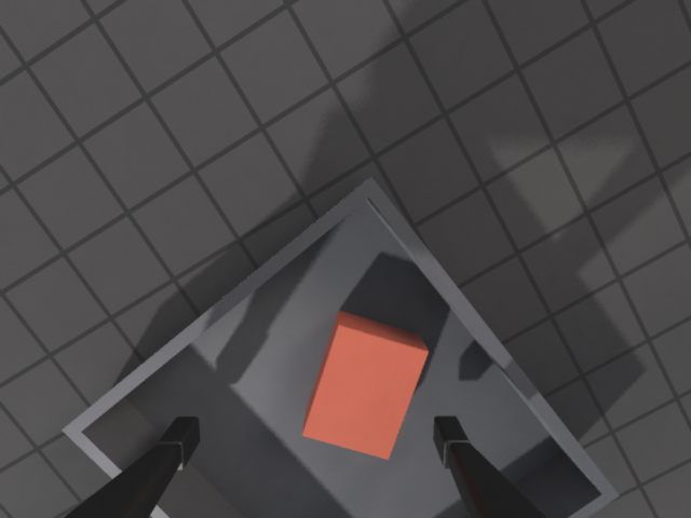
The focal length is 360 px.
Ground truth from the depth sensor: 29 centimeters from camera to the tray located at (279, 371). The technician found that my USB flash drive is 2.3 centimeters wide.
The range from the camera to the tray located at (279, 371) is 29 centimeters.
